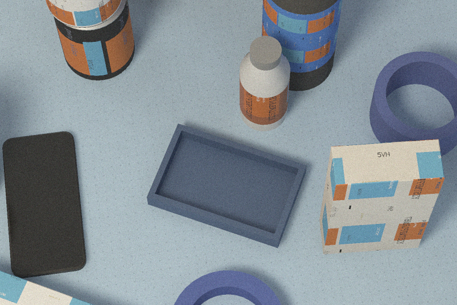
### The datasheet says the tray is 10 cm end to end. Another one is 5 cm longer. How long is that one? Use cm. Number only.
15

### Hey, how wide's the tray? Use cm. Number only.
6

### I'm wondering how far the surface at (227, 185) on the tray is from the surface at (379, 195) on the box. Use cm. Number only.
15

